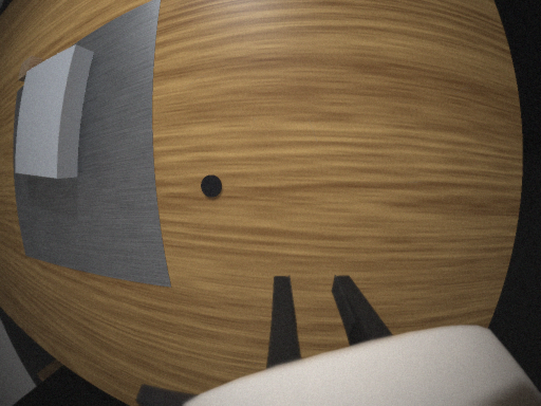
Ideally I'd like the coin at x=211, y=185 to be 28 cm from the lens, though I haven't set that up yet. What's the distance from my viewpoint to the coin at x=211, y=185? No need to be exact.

22 cm

